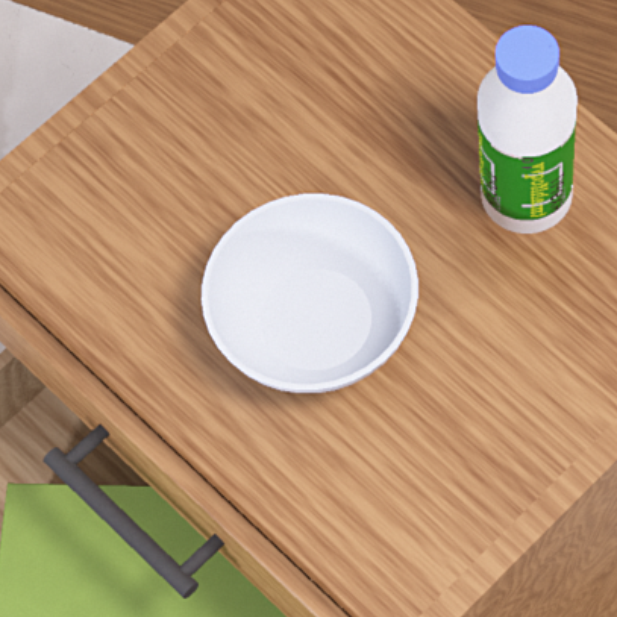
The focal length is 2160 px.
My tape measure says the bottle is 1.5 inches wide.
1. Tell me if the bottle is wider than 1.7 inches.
no
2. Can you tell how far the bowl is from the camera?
36 inches
